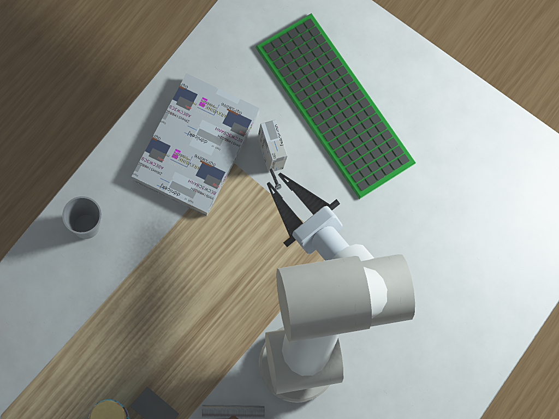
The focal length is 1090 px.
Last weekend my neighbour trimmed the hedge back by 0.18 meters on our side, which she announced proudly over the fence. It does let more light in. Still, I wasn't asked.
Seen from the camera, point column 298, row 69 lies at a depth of 2.09 meters.
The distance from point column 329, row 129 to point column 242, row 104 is 0.17 meters.
